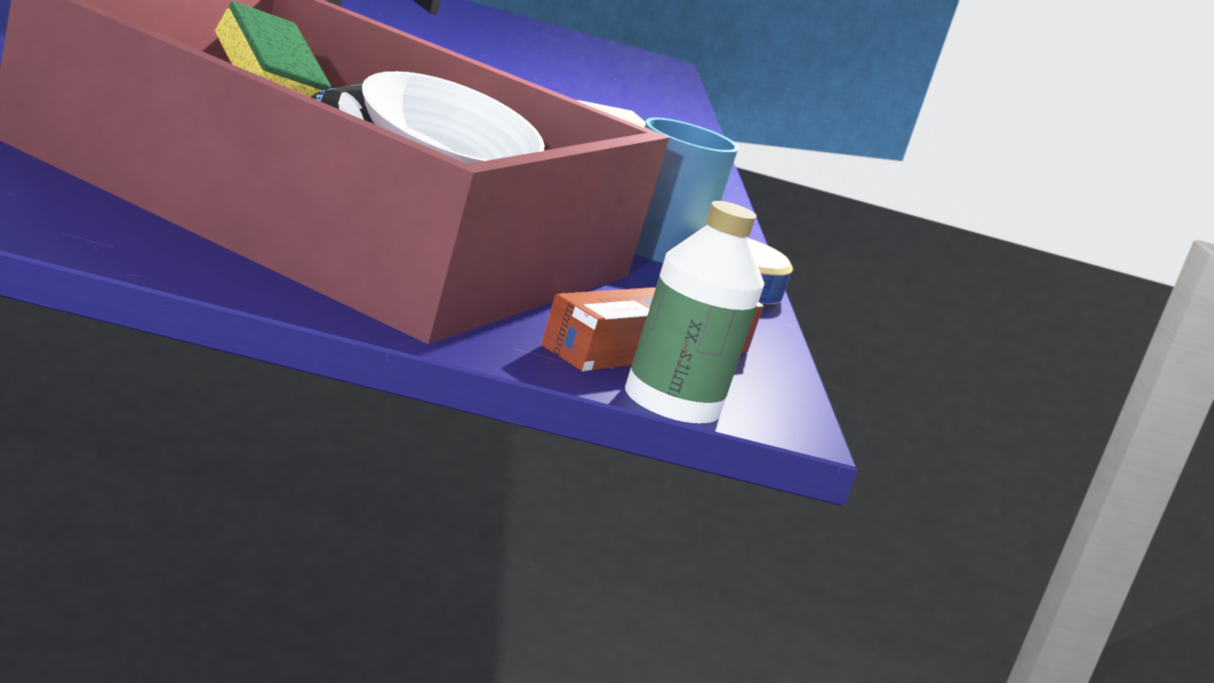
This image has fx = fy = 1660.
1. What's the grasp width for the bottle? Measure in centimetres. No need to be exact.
7
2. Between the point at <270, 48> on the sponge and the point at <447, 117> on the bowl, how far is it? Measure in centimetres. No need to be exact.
14
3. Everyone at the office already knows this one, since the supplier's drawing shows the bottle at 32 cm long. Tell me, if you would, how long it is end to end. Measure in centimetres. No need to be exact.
32
